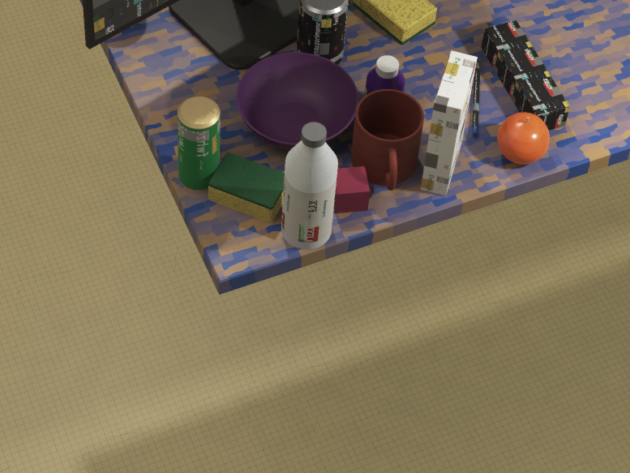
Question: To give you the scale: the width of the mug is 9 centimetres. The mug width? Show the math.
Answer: Real span ≈ 9.0 cm (from the question)
So the width is 9.0 cm.
